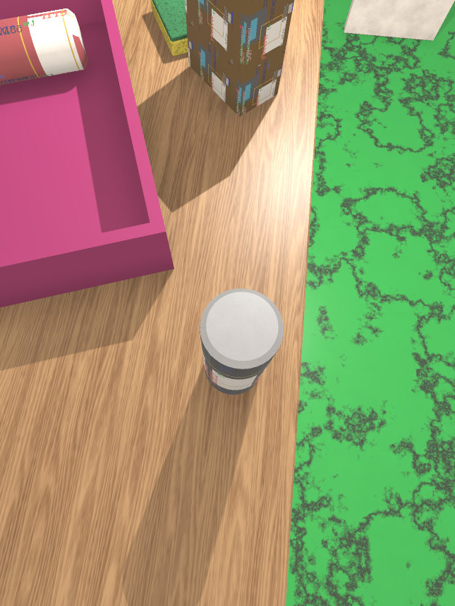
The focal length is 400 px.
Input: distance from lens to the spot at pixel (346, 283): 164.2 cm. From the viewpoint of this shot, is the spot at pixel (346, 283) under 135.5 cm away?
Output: no
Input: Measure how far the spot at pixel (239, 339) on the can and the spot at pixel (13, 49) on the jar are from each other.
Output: 56.8 cm
